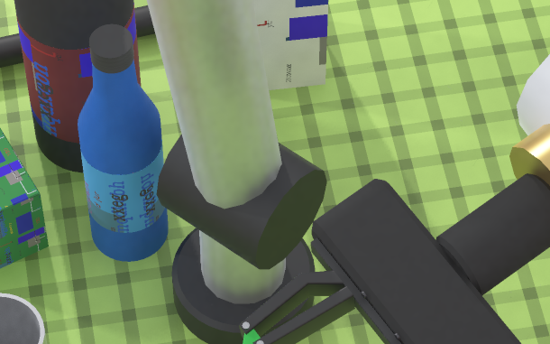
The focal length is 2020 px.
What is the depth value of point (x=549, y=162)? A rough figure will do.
I'd say 1.2 m.
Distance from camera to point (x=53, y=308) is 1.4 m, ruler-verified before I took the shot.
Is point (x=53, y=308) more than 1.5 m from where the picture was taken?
No
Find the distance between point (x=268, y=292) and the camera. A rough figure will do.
1.4 m from the camera.
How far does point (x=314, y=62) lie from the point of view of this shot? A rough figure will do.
It's 1.5 m away.
